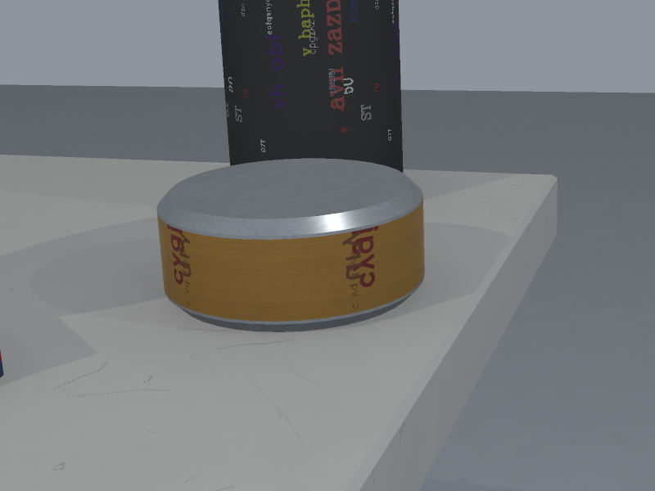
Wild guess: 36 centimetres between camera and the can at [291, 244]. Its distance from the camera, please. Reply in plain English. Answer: Somewhere near 32.6 centimetres.
